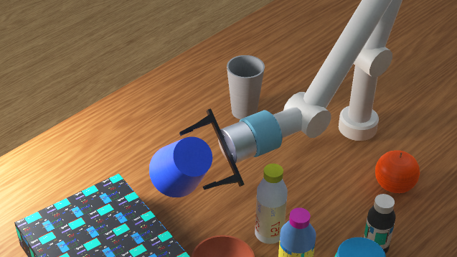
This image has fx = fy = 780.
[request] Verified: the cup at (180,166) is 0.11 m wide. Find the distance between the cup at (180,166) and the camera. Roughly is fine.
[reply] Along the camera's viewing axis, the cup at (180,166) is 1.6 m out.
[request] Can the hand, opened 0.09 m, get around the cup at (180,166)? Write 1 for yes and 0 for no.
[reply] 0
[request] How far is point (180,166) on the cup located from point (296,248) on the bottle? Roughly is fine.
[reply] The 3D distance between point (180,166) on the cup and point (296,248) on the bottle comes to 0.29 m.
